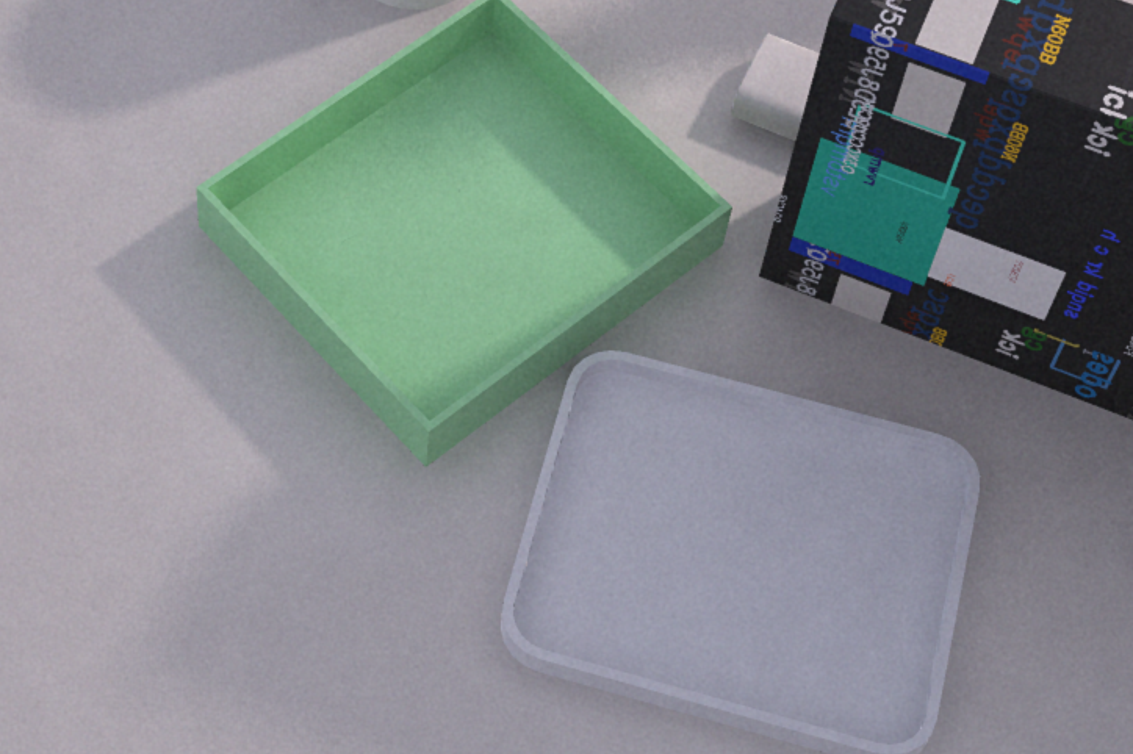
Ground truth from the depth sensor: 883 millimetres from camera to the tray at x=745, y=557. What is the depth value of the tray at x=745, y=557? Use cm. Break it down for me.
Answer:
Depth = 88.3 cm (your figure)
So the depth is 88.3 cm.
